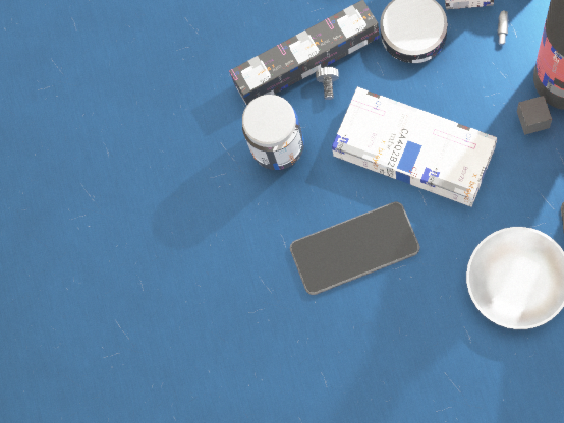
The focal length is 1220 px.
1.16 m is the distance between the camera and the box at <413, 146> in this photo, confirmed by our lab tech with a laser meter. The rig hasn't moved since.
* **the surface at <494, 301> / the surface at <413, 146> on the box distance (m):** 0.17
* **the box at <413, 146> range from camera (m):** 1.16
